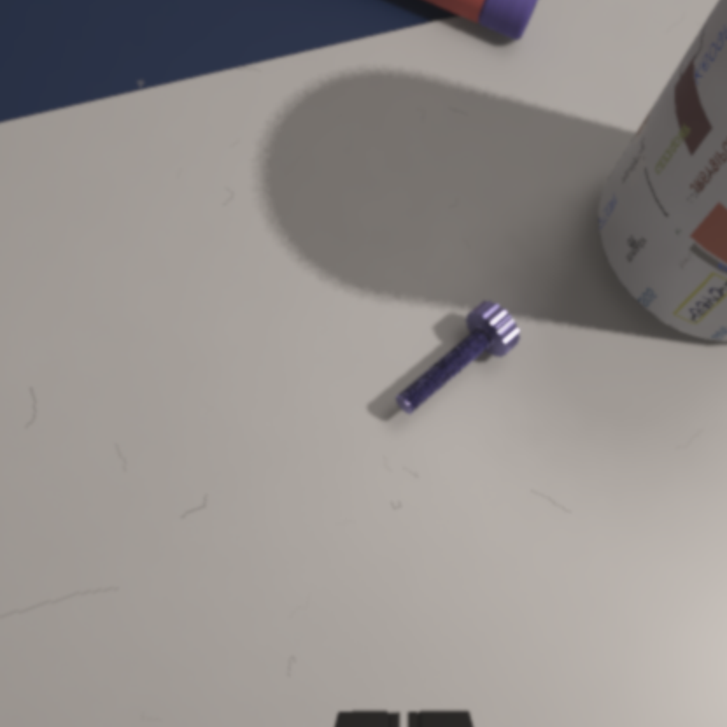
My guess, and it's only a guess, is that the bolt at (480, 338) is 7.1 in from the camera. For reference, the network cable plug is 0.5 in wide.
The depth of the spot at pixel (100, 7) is 10.5 in.
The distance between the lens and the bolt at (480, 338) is 8.9 in.
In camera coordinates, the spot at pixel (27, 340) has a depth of 8.8 in.
